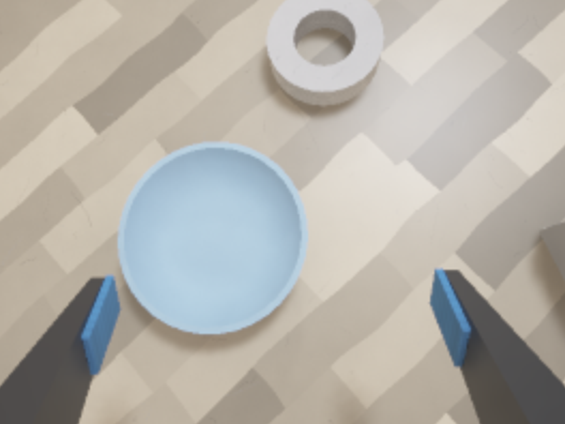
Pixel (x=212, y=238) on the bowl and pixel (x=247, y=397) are 7.7 centimetres apart.
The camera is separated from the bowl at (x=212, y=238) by 27 centimetres.
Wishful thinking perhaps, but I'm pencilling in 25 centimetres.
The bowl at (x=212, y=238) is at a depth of 27 centimetres.
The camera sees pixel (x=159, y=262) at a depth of 26.6 centimetres.
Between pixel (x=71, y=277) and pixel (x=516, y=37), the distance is 26.6 centimetres.
